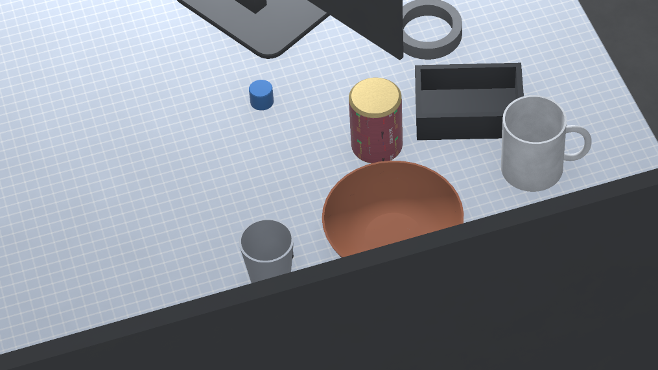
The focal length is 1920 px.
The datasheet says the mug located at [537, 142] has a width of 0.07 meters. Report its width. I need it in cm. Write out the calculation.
Real span: about 7.0 cm (as stated)
No estimate is needed, so the answer is 7.0 cm.
